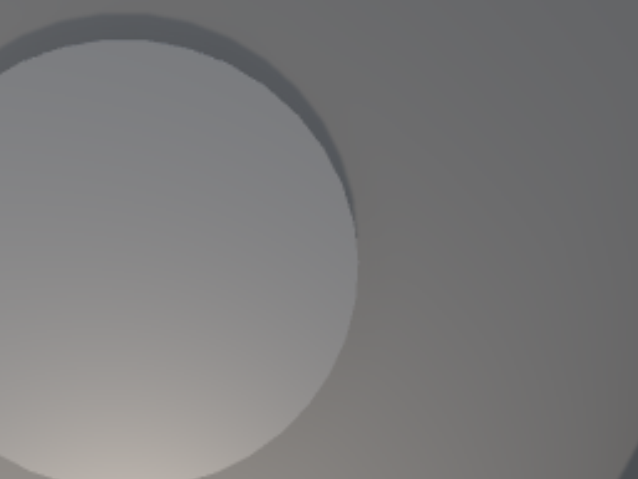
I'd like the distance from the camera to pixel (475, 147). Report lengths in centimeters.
around 18.8 centimetres
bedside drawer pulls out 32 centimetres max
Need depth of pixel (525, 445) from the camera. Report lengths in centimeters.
around 20.6 centimetres
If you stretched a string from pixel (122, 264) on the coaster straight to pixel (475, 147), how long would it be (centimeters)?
around 6.9 centimetres
